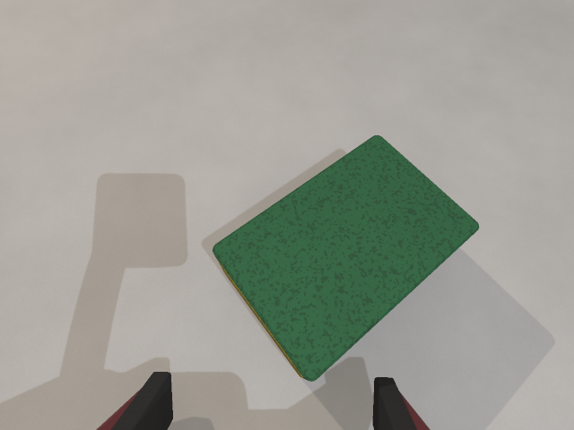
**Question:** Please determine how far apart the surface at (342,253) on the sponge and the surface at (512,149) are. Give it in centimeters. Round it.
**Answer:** 14 centimetres.

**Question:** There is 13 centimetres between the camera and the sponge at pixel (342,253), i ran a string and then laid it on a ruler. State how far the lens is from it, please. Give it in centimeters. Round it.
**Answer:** 13 centimetres.

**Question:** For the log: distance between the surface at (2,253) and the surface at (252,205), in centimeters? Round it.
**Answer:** 13 centimetres.

